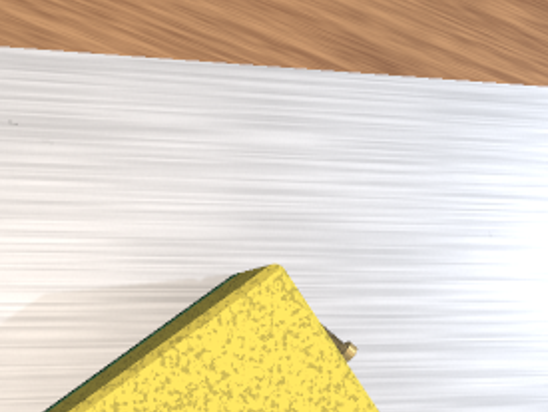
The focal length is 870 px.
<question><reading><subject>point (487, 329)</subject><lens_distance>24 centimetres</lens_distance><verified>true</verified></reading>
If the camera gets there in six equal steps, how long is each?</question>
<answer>4 centimetres</answer>
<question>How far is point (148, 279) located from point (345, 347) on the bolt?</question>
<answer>5.3 centimetres</answer>
